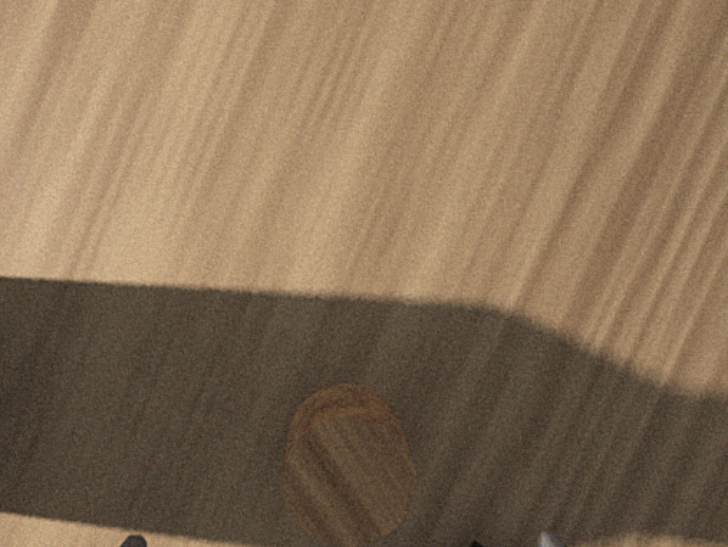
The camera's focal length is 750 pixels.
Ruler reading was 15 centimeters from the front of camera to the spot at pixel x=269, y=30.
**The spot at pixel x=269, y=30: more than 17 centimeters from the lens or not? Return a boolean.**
false

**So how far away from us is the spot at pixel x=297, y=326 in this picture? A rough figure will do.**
That's 16 centimeters.

